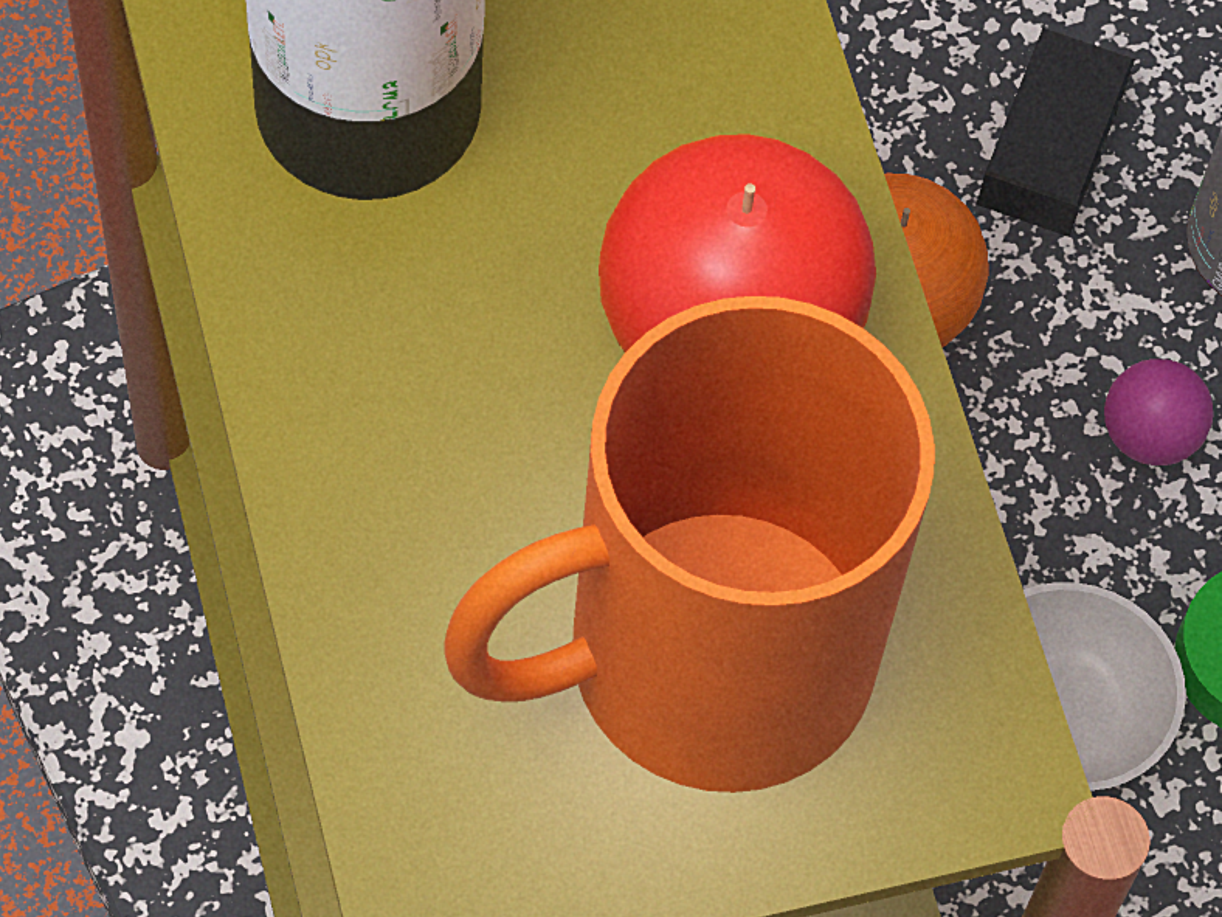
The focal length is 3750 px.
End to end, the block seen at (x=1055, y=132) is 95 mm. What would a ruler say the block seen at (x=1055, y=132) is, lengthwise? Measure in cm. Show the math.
True span: about 9.5 cm (your figure)
No estimate is needed, so the answer is 9.5 cm.
